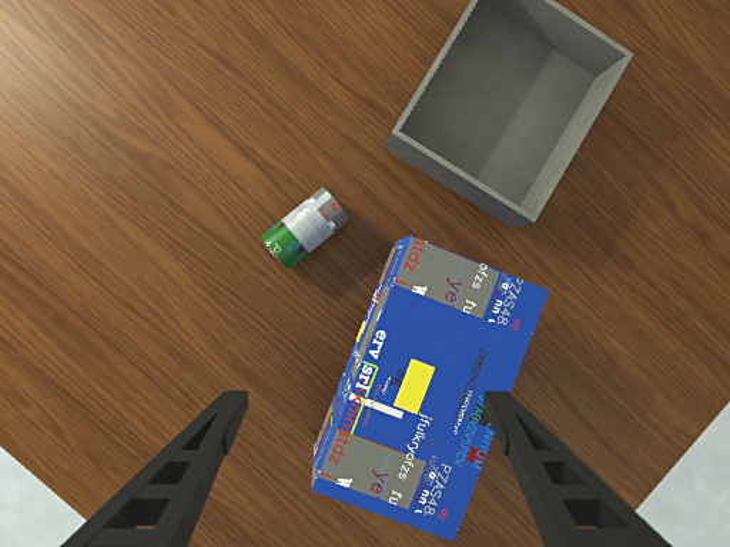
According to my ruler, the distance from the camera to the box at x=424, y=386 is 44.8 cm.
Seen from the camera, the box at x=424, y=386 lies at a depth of 44.8 cm.
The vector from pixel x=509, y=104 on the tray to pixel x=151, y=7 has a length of 40.9 cm.
